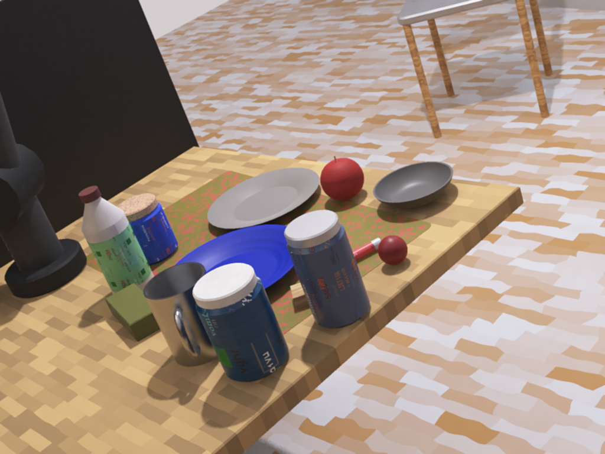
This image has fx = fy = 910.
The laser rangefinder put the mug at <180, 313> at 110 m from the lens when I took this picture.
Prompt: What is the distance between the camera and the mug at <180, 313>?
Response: Roughly 110 centimeters. The 110 m figure must have the wrong number or unit.

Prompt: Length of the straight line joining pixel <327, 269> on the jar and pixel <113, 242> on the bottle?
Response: 40.5 centimeters

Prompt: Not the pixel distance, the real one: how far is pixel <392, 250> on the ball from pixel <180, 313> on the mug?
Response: 29 centimeters

